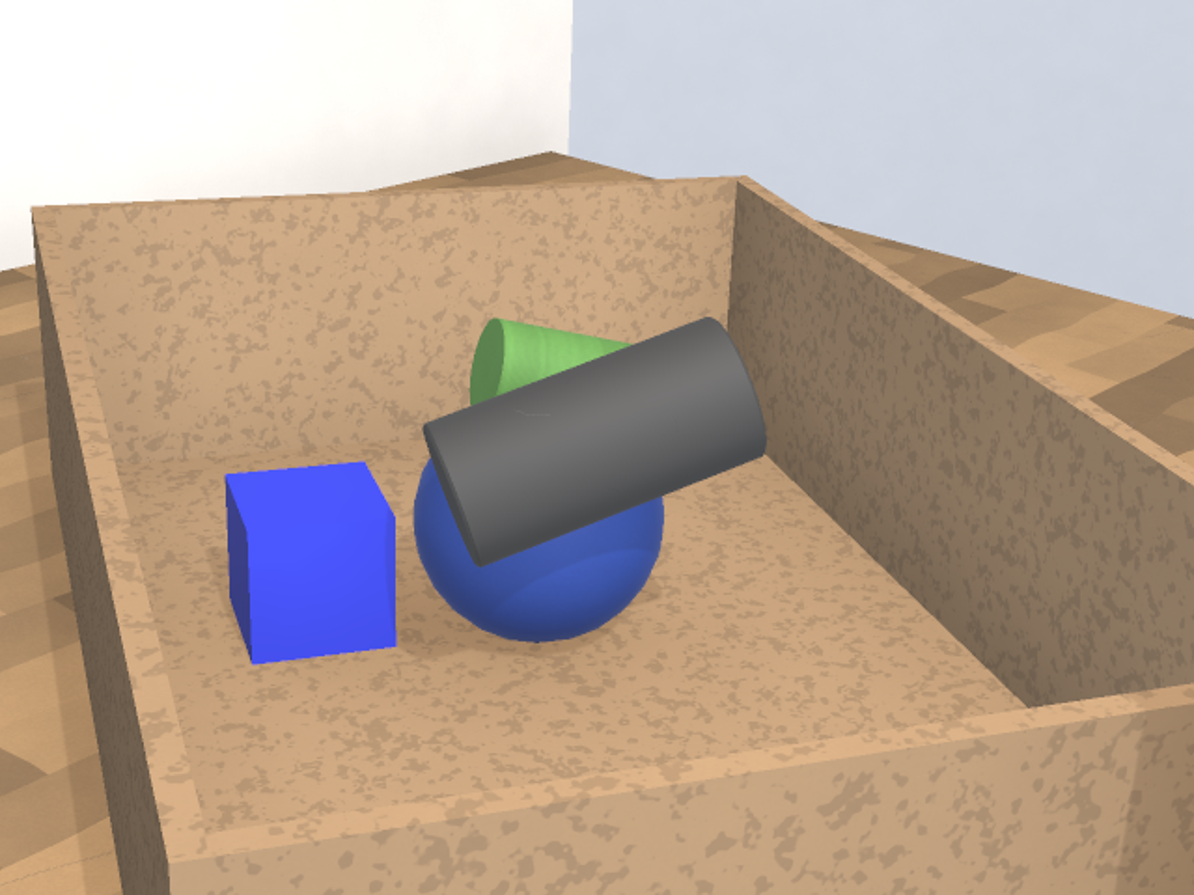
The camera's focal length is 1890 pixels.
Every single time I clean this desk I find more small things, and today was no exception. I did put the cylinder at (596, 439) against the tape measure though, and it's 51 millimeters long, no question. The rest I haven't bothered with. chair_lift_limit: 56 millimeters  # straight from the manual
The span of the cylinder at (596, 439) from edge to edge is 24 millimeters.
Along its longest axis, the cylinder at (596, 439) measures 51 millimeters.
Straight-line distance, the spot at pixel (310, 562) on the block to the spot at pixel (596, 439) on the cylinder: 62 millimeters.
